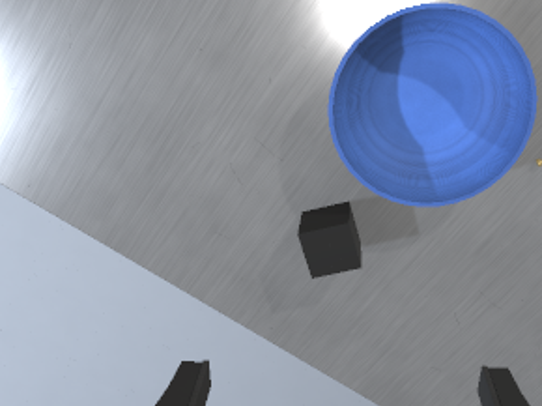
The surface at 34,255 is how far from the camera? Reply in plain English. It's about 121 centimetres away.
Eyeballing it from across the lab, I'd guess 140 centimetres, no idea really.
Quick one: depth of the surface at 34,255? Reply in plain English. Maybe 121 centimetres.
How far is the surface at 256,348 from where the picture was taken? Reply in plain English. I'd say 123.8 centimetres.
